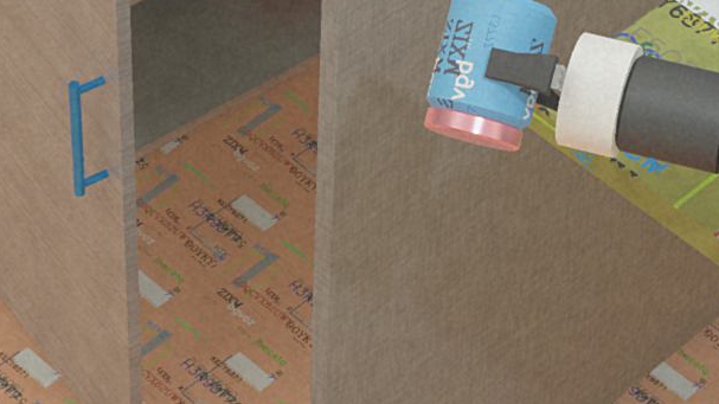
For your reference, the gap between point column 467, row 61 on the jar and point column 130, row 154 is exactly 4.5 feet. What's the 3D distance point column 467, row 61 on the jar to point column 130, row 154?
4.5 feet

